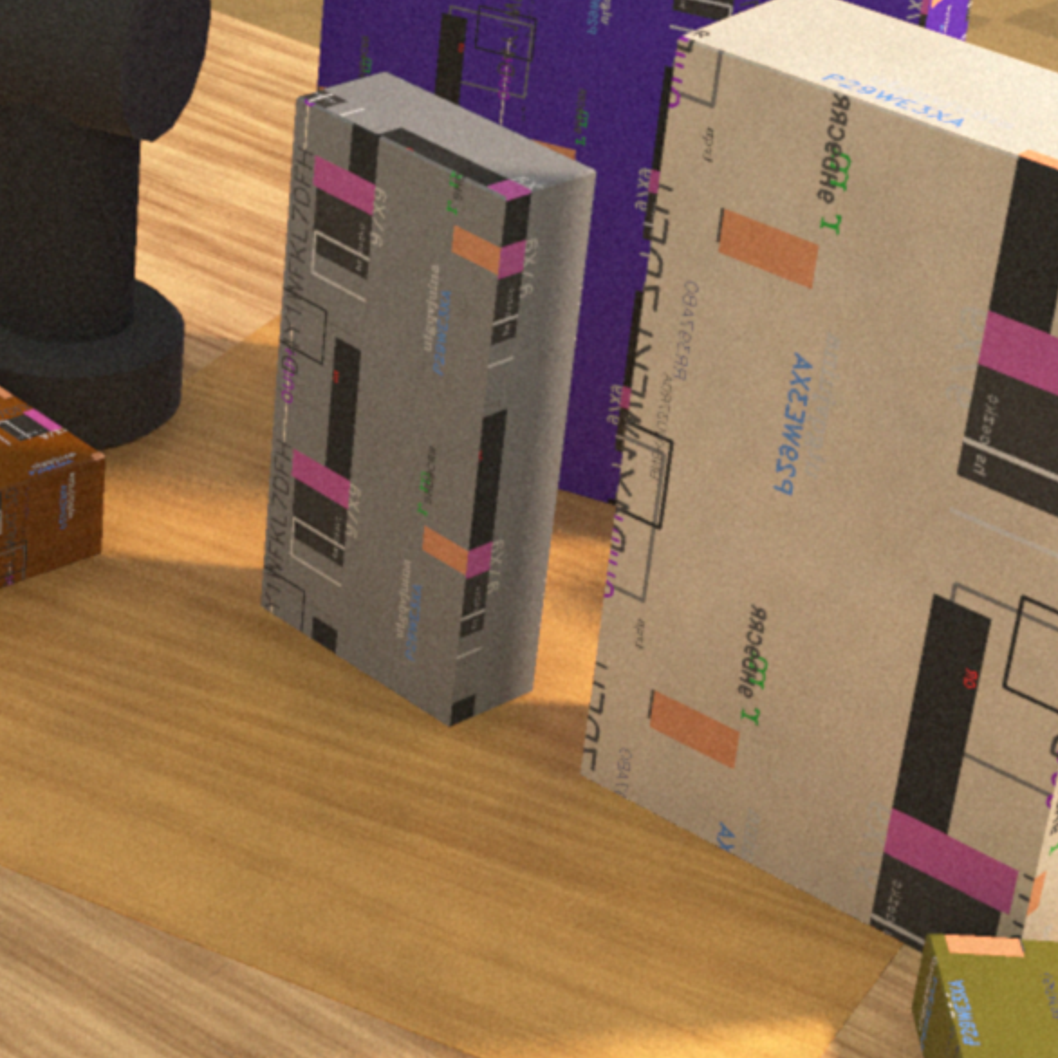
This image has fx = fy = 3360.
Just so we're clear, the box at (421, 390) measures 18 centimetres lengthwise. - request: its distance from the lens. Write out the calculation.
Real span = 18.0 cm (from the question)
Endpoints: (379, 681), (450, 103)
Span in pixels = sqrt((450 - 379)**2 + (681 - 103)**2) = 582 px
Distance = focal length * real span / span in pixels = 3360 * 18.0 / 582 = 103.9 cm
